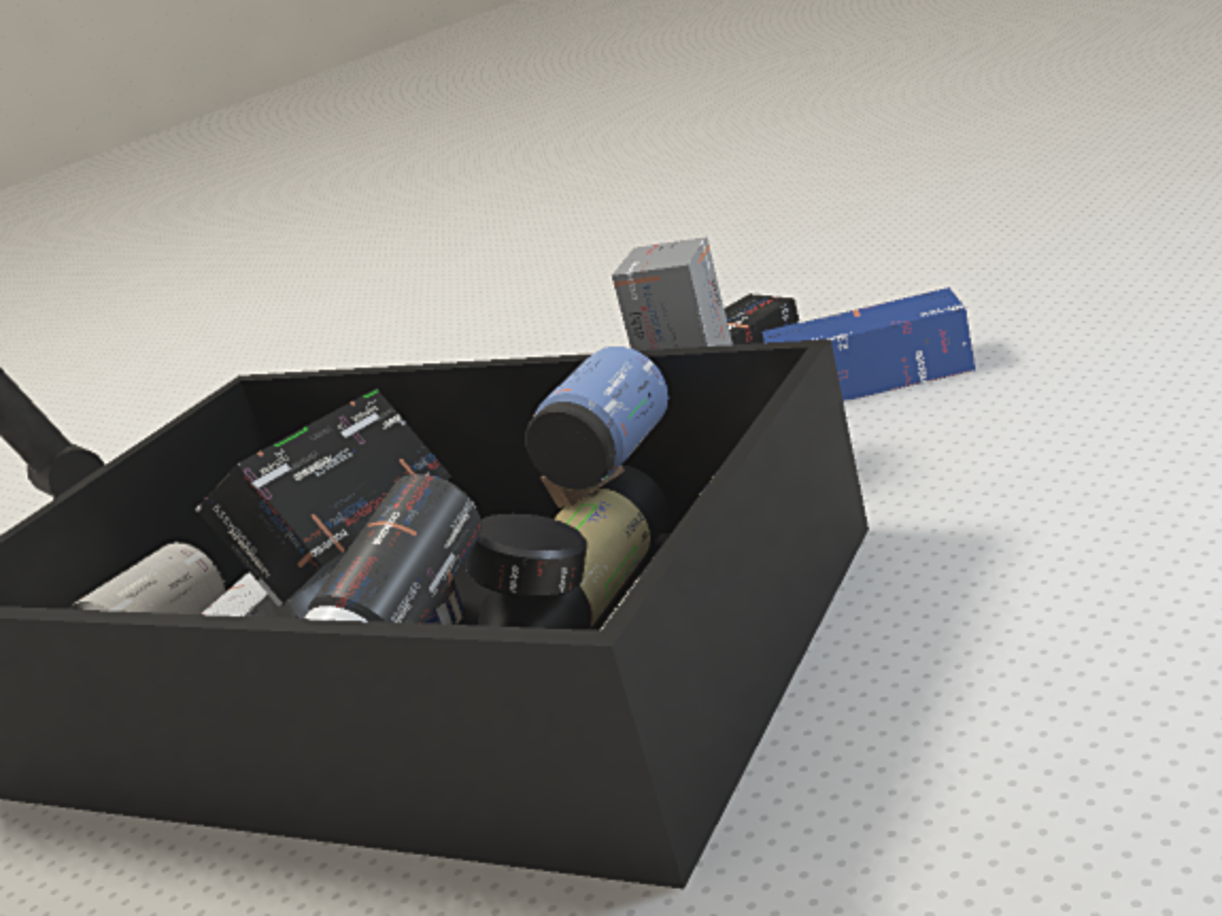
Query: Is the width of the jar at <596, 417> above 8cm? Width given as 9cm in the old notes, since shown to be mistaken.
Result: no
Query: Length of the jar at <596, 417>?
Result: roughly 12cm
